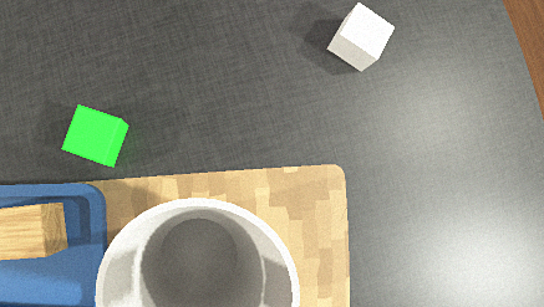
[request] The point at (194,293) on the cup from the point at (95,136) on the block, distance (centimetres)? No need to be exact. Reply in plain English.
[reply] As the crow flies, the point at (194,293) on the cup to the point at (95,136) on the block is 12 centimeters.
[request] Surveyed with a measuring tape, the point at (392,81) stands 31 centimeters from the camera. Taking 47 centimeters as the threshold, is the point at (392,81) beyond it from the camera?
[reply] No.
